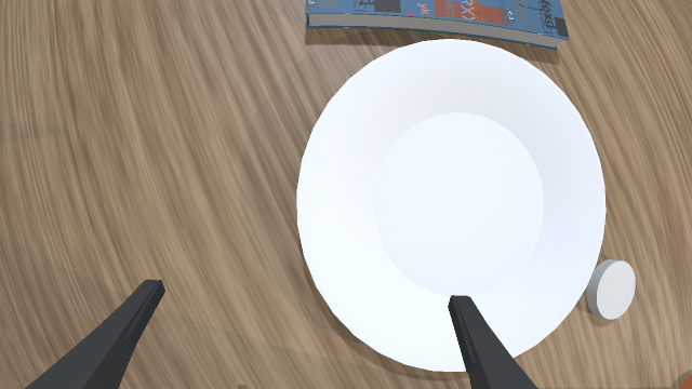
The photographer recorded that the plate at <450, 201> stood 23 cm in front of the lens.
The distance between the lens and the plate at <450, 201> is 23 cm.
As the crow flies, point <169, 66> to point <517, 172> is 27 cm.
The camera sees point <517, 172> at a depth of 23 cm.
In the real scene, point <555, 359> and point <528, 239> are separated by 11 cm, point to point.
